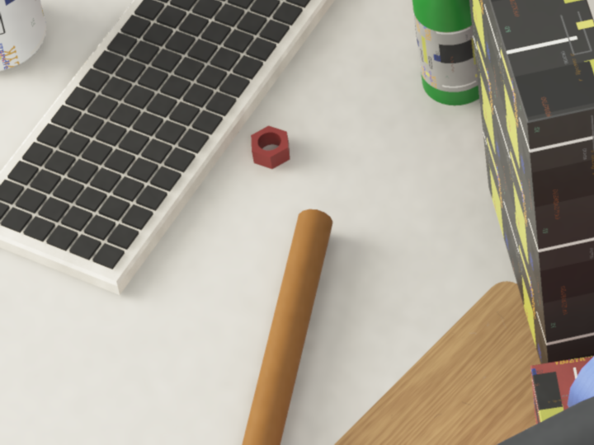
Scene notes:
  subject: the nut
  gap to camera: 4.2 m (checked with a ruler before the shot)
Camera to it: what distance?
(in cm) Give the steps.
Depth = 420.0 cm, as given
No estimate is needed, so the answer is 420.0 cm.
